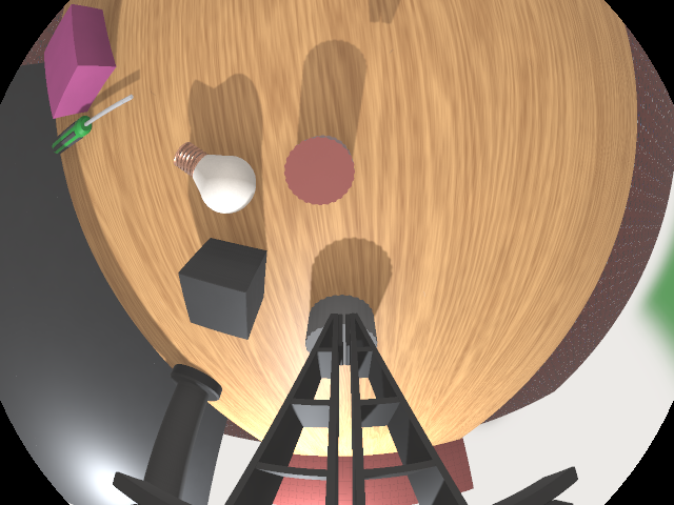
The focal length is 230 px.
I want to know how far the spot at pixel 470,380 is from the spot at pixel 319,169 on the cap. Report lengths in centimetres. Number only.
36.2
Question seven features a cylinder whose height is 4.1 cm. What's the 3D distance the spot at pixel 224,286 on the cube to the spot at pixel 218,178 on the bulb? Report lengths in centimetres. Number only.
5.9
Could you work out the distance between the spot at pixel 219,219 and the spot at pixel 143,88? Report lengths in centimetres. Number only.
12.2
